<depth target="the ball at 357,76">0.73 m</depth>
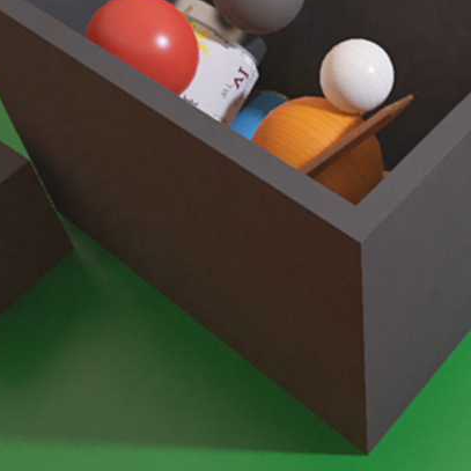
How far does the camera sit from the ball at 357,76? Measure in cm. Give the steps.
Distance from the camera ~ 73.0 cm (from the question)
No estimate is needed, so the answer is 73.0 cm.
